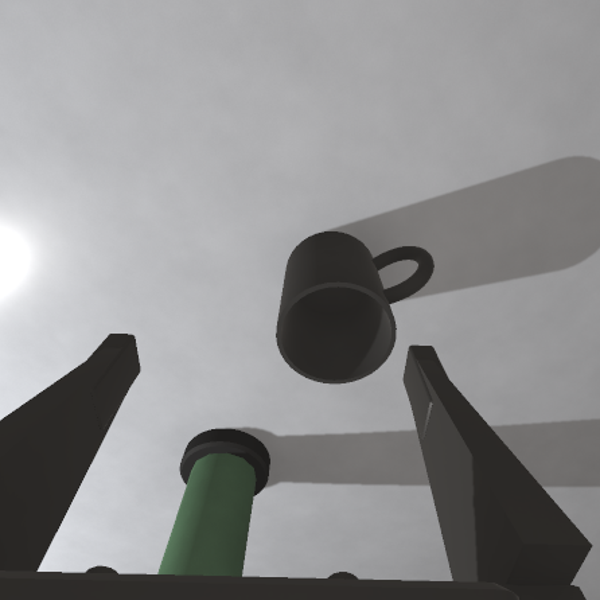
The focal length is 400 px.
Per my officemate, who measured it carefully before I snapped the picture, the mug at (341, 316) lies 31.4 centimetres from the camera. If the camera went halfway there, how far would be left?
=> 15.7 centimetres.
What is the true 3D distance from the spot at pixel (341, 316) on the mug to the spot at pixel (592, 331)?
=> 21.5 centimetres.
